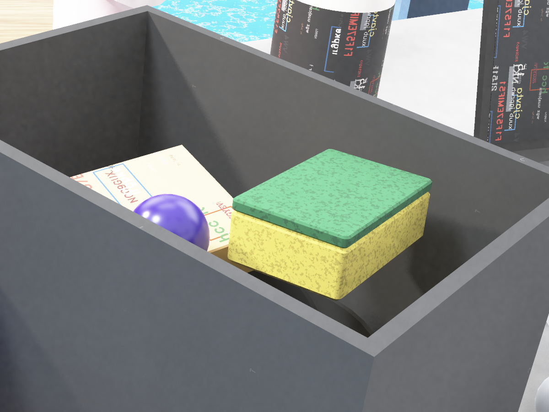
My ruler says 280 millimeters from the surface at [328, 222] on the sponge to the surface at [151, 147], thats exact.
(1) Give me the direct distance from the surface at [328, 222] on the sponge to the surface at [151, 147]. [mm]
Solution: 280 millimeters
